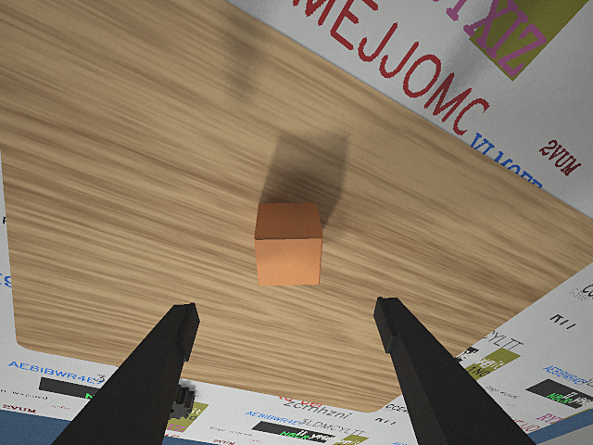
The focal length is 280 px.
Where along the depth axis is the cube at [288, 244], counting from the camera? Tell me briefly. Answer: Looks like 143 mm.
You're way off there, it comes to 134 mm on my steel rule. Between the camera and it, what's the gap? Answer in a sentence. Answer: The stated value is 134 mm.
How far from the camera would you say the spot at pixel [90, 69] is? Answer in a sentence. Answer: It's 118 mm away.
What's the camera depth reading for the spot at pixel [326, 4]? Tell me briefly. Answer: 109 mm.
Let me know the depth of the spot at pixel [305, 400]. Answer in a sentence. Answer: The depth is 299 mm.
